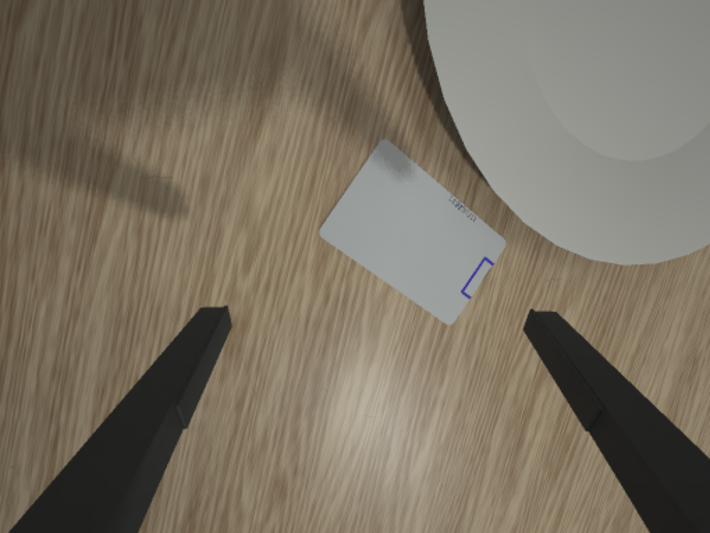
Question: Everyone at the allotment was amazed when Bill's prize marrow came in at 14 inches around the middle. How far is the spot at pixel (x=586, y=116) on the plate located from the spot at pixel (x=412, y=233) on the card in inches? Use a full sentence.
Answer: Measured point to point, the spot at pixel (x=586, y=116) on the plate and the spot at pixel (x=412, y=233) on the card are 4.3 inches apart.

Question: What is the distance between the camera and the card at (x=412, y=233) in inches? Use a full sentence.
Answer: The camera is separated from the card at (x=412, y=233) by 6.6 inches.

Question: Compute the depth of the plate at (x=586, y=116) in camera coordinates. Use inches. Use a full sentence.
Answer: Seen from the camera, the plate at (x=586, y=116) lies at a depth of 7 inches.

